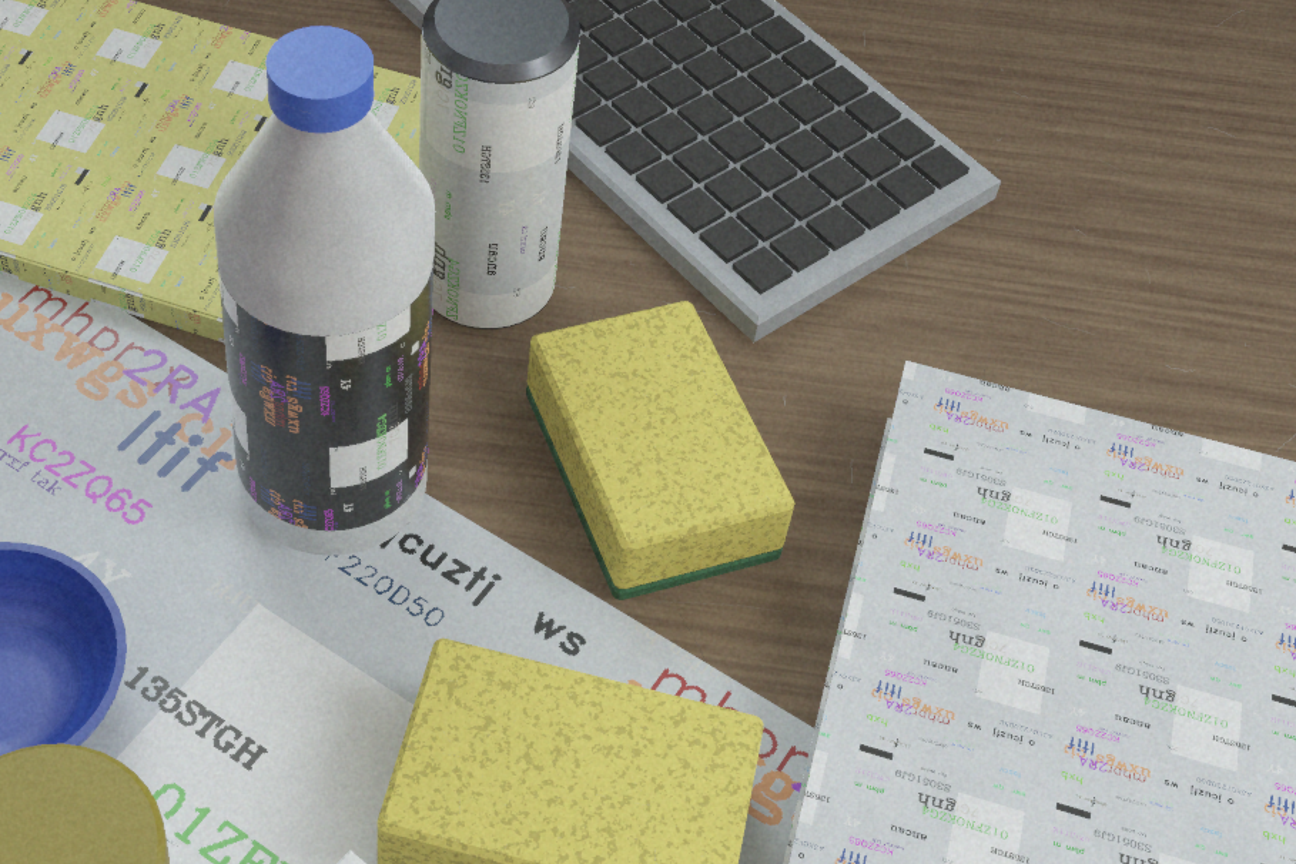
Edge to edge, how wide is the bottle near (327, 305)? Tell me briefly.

It measures about 6.4 cm.

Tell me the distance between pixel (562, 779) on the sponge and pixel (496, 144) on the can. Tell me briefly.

Roughly 21.2 cm in a straight line.

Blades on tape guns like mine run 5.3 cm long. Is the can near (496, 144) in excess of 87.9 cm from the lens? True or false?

False.

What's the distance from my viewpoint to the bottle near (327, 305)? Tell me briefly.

About 58.5 cm.

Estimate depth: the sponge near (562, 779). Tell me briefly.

Roughly 59.2 cm.

